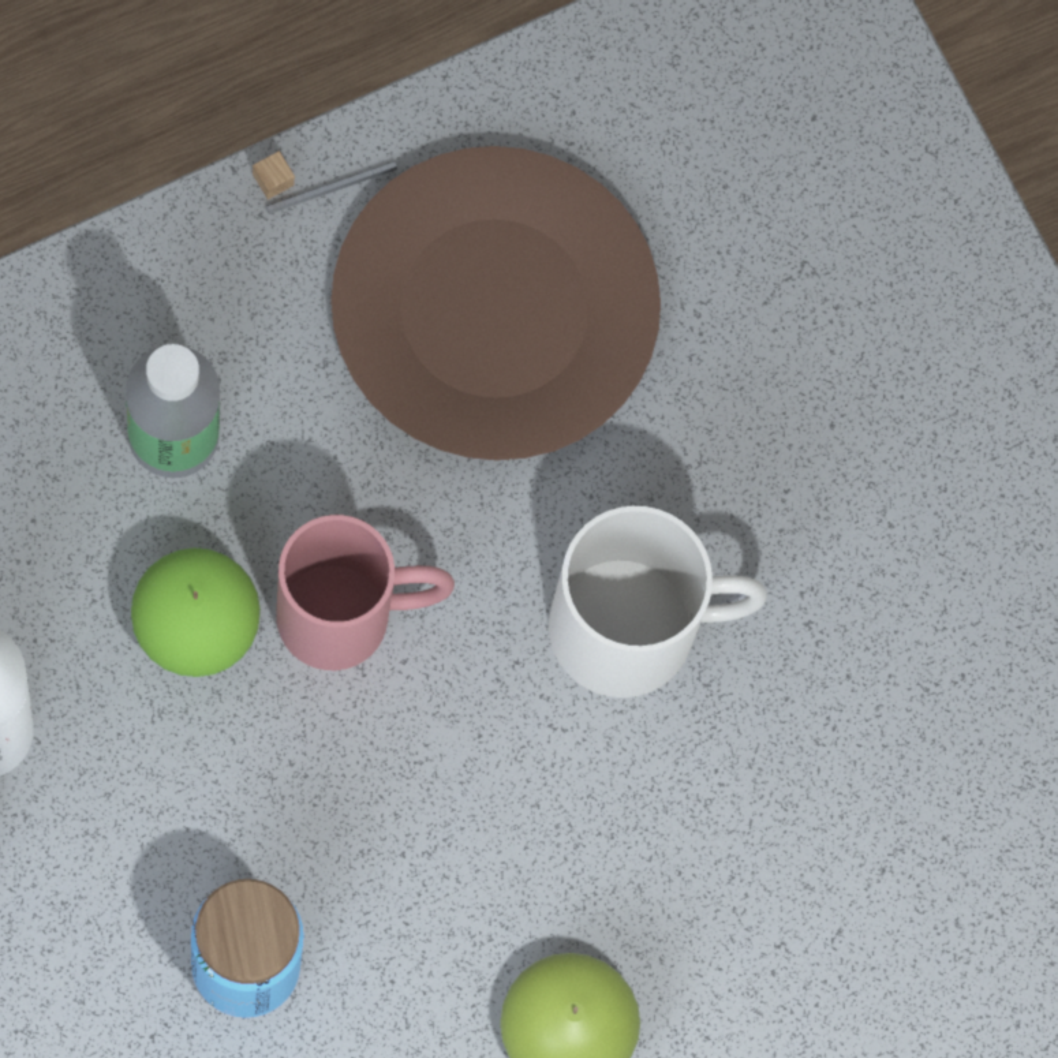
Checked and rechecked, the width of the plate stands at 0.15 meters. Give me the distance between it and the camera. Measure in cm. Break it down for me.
Physical size ≈ 15.0 cm (from the question)
Opposite edges: (332, 303), (660, 303)
Size in the image = 660 − 332 = 328 px
Focal length ≈ 5090 px
Distance from the camera = focal length × physical size / size in the image = 5090 × 15.0 / 328 = 232.8 cm
